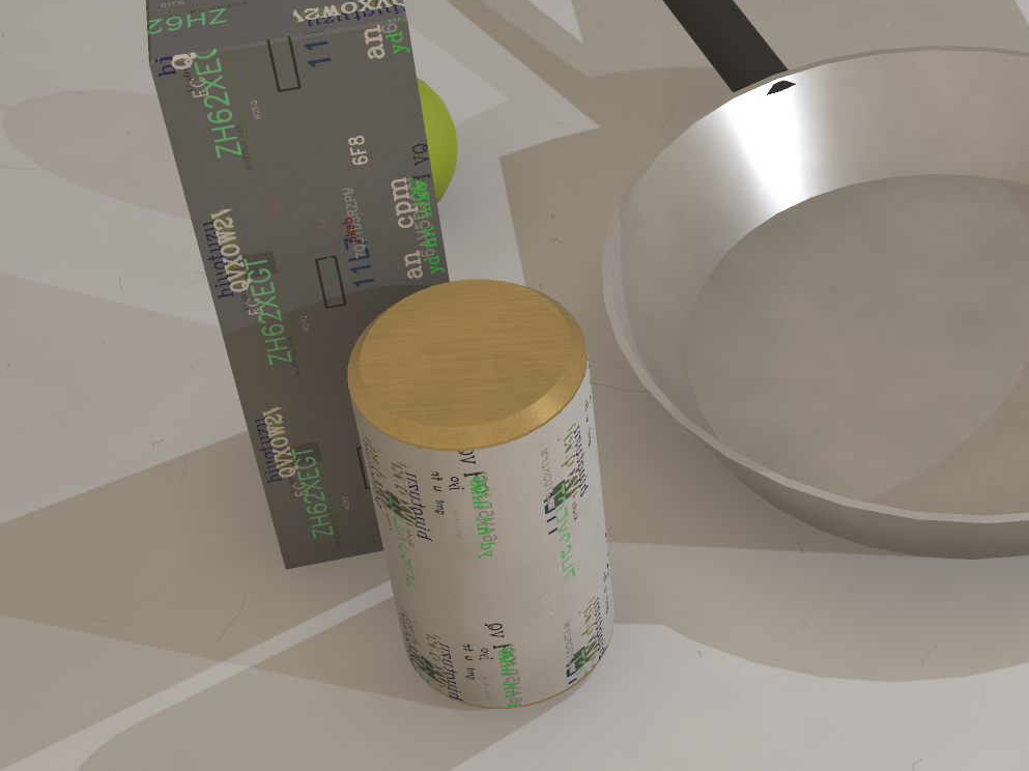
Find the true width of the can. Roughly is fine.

Approximately 6 centimetres.

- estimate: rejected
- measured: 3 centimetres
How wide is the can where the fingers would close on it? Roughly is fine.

3 centimetres wide.

